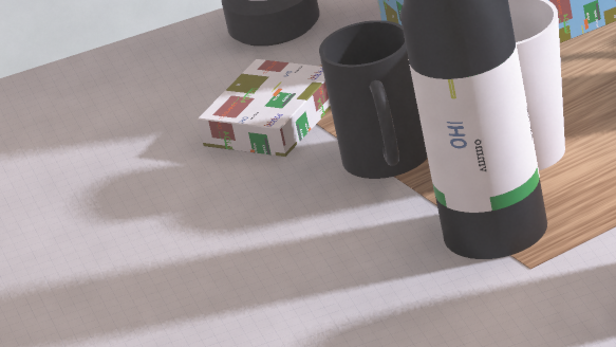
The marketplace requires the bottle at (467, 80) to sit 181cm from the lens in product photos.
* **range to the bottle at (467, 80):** 245cm
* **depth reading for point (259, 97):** 274cm
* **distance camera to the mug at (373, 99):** 262cm
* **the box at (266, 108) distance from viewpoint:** 272cm
